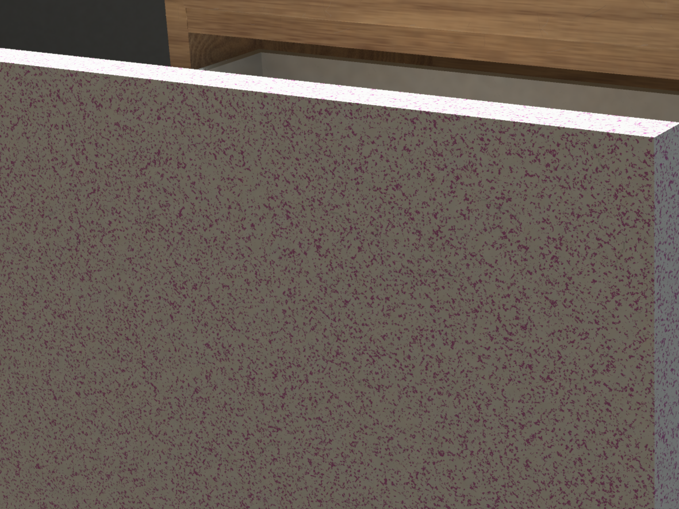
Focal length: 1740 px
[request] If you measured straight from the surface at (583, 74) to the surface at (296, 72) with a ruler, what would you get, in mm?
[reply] Approx. 251mm
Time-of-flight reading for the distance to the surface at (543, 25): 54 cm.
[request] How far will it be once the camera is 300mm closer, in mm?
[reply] 240mm
